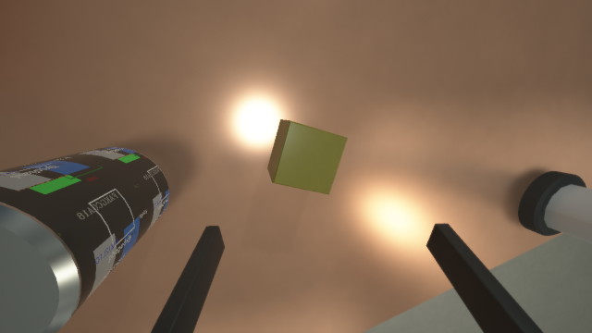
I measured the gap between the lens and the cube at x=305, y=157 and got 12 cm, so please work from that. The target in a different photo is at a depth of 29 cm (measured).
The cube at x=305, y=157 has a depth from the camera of 12 cm.
